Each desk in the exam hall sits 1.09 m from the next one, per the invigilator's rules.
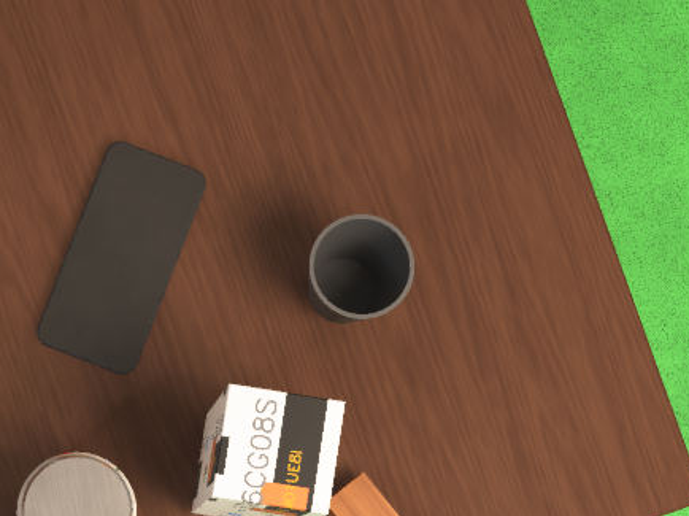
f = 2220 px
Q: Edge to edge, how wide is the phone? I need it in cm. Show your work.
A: Distance ≈ 155.4 cm
Edges: (71, 238), (171, 277)
Size in the image = sqrt((171 - 71)^2 + (277 - 238)^2) = 107 px
Physical size = distance * size in the image / focal length = 155.4 * 107 / 2220 = 7.5 cm
